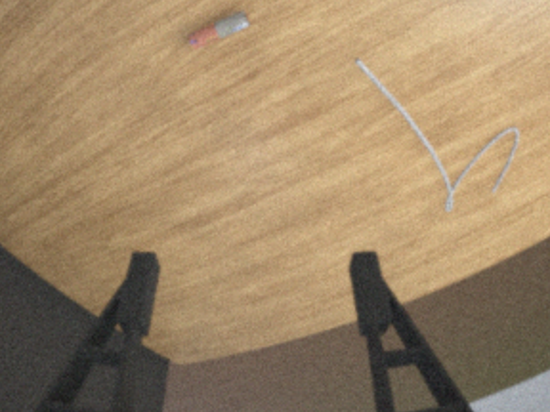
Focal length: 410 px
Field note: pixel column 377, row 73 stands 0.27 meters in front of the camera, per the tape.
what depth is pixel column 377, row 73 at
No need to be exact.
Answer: According to the information above, 0.27 meters.
